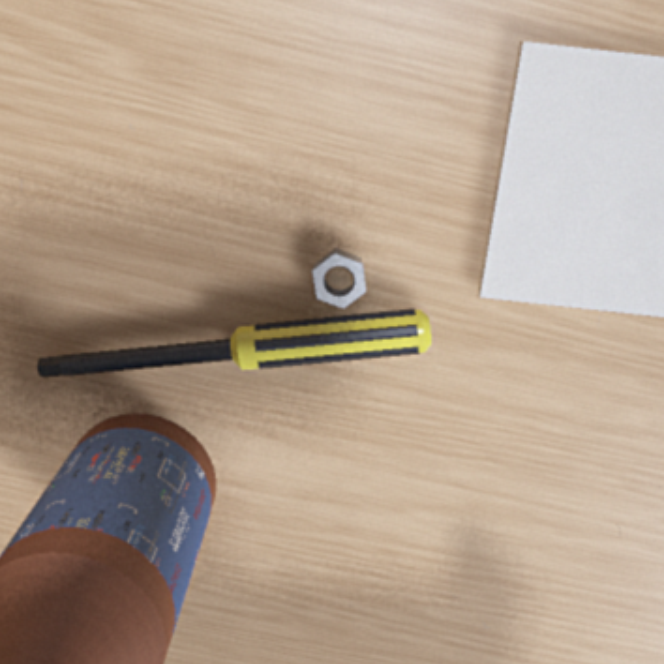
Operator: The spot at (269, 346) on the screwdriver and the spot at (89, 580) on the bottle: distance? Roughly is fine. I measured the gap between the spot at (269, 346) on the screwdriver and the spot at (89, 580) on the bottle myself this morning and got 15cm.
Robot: 15cm
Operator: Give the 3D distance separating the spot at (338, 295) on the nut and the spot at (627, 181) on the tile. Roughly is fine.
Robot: about 16cm
